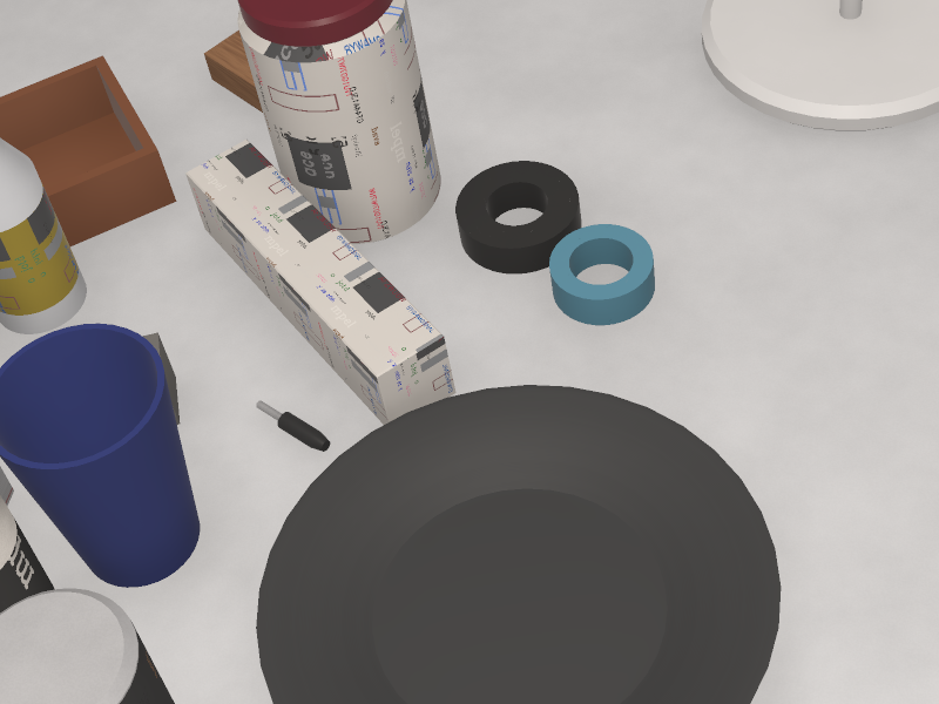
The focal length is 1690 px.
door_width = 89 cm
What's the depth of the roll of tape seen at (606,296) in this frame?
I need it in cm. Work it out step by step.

True size ≈ 5.1 cm
Endpoints: (551, 274), (654, 274)
Size in pixels = 654 - 551 = 103 px
Distance from the camera = focal length · true size / size in pixels = 1690 · 5.1 / 103 = 83.7 cm
